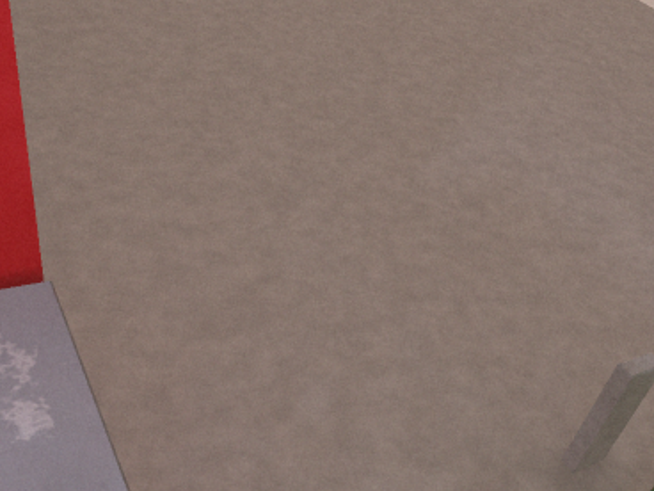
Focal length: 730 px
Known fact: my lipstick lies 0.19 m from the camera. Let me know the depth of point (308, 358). approximately 1.8 m
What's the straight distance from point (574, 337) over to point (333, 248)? approximately 0.74 m
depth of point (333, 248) approximately 2.18 m
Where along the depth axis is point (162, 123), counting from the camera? approximately 2.59 m
